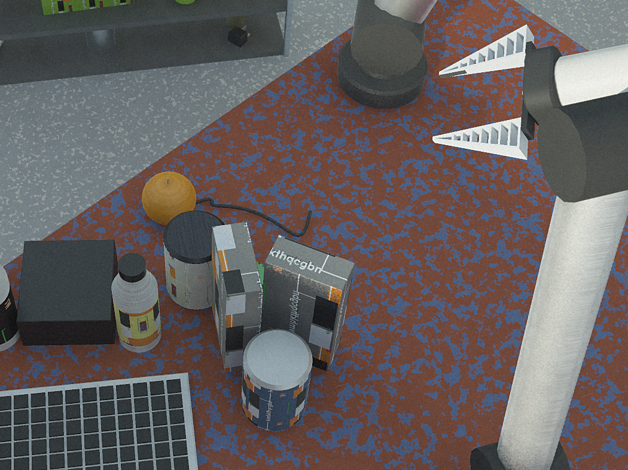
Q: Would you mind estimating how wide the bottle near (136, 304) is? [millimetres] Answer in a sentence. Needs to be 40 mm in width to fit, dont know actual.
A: Edge to edge, the bottle near (136, 304) spans 49 mm.
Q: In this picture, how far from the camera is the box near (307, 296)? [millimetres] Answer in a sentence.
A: The z-distance from the camera to the box near (307, 296) is 1170 mm.
